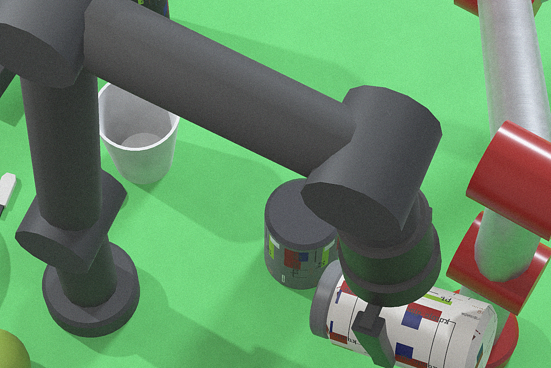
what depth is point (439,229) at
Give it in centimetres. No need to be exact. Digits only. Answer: 154
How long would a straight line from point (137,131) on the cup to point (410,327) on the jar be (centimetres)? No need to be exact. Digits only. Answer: 49
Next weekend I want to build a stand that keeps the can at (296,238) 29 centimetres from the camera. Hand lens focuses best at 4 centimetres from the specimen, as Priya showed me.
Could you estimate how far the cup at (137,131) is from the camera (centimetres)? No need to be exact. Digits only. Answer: 157
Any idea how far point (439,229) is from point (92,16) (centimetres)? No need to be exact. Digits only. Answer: 65
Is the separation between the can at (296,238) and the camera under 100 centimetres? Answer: No.
